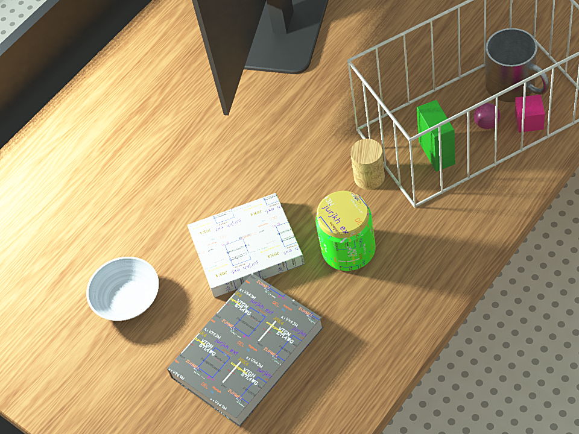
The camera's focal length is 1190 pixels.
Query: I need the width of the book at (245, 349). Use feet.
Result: 0.5 feet.
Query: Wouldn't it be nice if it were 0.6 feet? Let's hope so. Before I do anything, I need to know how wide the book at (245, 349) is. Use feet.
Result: 0.5 feet.
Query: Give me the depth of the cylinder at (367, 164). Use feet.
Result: 6.1 feet.
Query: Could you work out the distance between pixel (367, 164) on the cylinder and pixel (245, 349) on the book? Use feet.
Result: 1.1 feet.
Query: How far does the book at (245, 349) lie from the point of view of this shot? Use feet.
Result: 5.7 feet.
